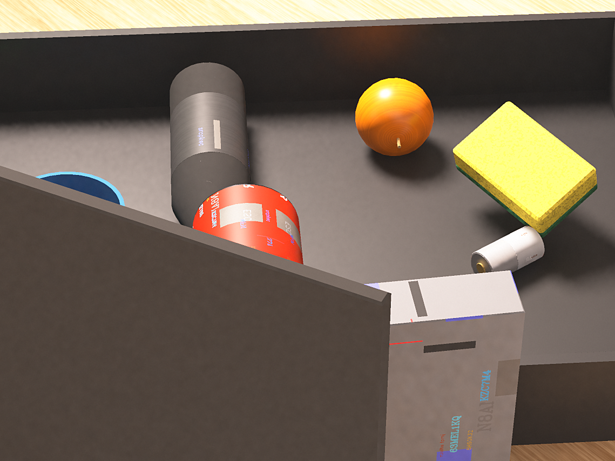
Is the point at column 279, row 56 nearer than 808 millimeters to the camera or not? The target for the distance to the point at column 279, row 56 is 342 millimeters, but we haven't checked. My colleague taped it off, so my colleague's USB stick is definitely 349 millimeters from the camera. No
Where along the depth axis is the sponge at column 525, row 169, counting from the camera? 1372 millimeters
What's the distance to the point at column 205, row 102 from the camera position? 1429 millimeters
